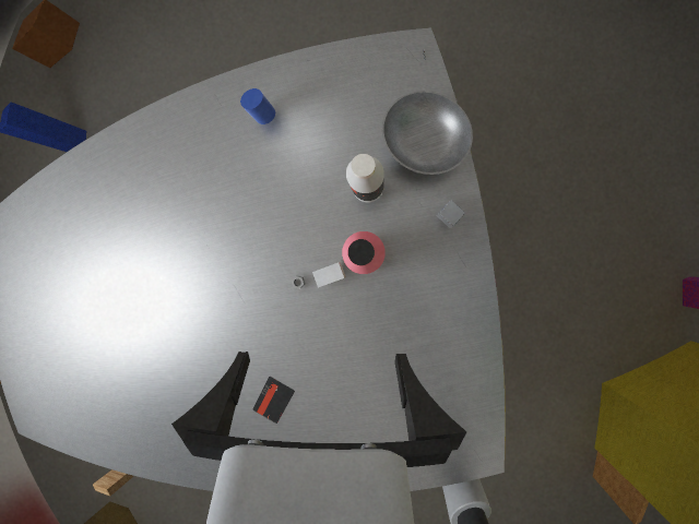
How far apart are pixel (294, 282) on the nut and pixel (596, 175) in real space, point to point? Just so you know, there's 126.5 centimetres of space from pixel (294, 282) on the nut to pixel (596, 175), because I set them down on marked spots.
Measured in 3D, the distance from pixel (294, 282) on the nut to pixel (596, 175) is 126.5 centimetres.
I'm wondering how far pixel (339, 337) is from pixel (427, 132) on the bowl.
The straight-line distance between pixel (427, 132) on the bowl and pixel (339, 337) is 28.5 centimetres.
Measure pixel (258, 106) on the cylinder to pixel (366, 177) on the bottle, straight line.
The Euclidean distance from pixel (258, 106) on the cylinder to pixel (366, 177) on the bottle measures 17.9 centimetres.
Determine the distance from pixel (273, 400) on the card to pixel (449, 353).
The 3D distance between pixel (273, 400) on the card and pixel (449, 353) comes to 24.6 centimetres.
